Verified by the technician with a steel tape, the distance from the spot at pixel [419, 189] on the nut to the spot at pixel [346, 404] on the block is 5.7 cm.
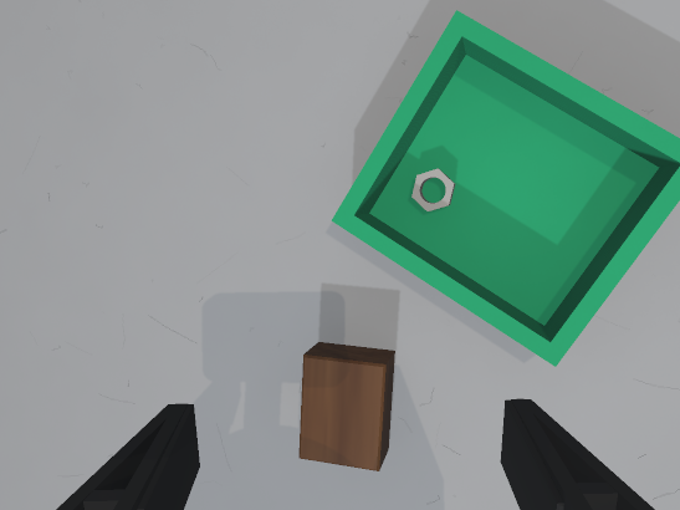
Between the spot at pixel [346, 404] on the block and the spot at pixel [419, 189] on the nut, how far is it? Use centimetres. 5.7 cm
